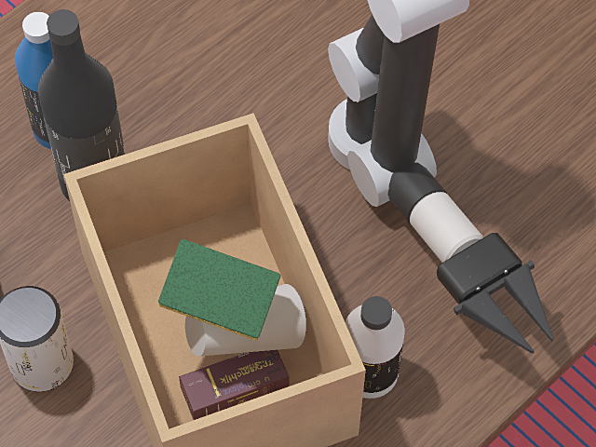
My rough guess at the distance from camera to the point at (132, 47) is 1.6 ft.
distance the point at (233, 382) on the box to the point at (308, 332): 0.3 ft
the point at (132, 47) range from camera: 6.4 ft
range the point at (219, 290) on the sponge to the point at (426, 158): 1 ft
